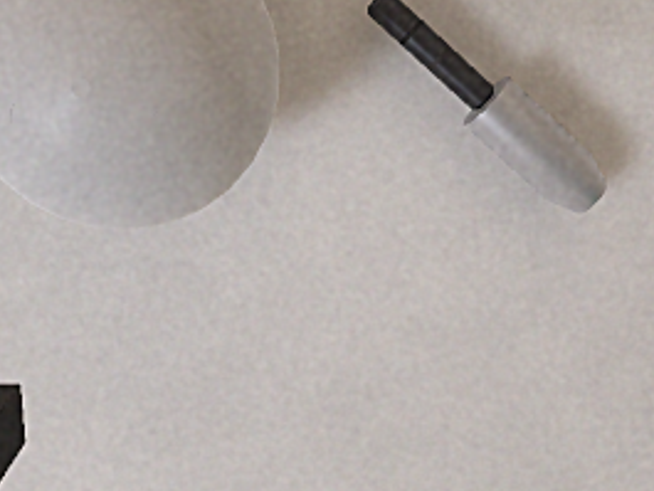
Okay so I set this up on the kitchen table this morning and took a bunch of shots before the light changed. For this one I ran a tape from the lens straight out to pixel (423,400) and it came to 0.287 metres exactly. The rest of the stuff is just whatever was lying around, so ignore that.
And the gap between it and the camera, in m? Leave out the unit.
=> 0.287
